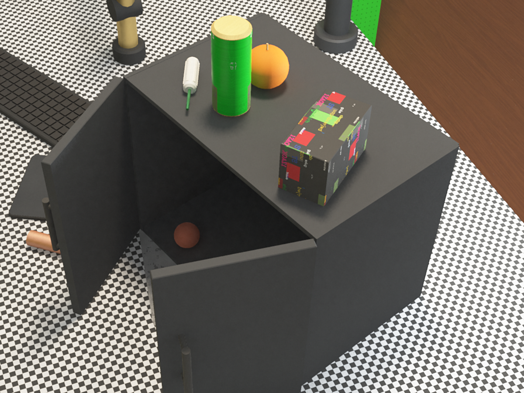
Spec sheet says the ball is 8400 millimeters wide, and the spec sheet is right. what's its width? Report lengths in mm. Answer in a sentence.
Roughly 41 millimeters. The 8400 millimeters figure must have the wrong number or unit.

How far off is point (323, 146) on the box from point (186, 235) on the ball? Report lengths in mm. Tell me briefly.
Approximately 437 millimeters.

